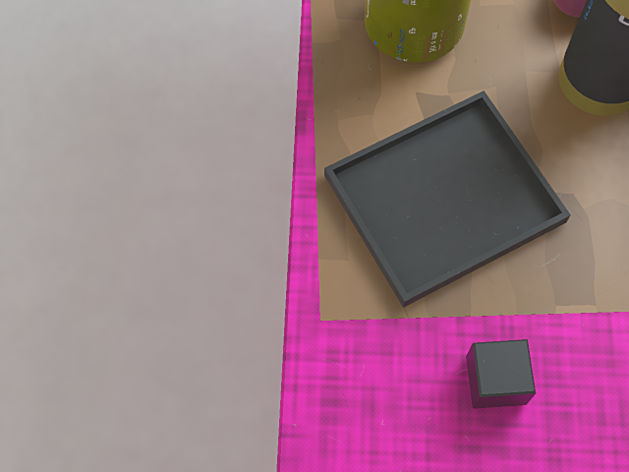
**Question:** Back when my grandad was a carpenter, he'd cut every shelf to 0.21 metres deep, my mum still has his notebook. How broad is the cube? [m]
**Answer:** ~0.034 metres

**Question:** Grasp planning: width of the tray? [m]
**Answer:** ~0.116 metres

